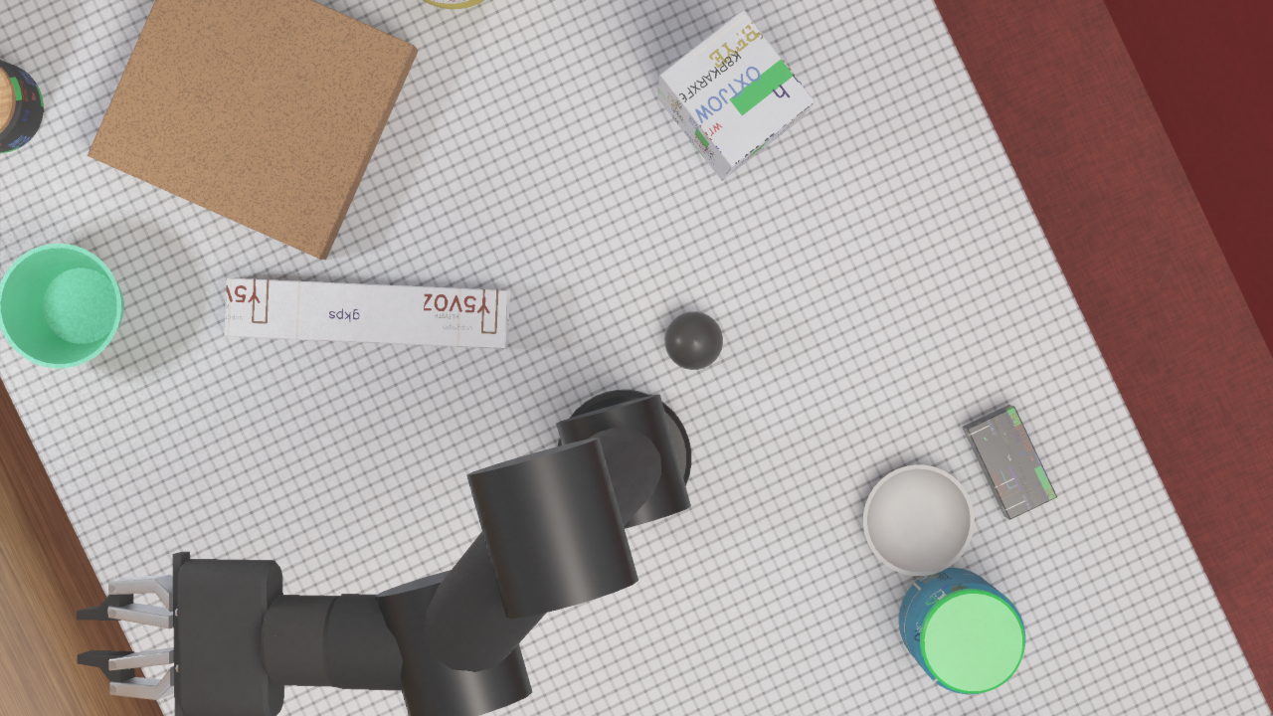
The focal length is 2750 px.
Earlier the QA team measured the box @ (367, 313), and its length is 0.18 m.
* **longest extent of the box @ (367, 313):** 0.18 m
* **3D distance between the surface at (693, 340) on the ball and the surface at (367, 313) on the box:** 0.21 m
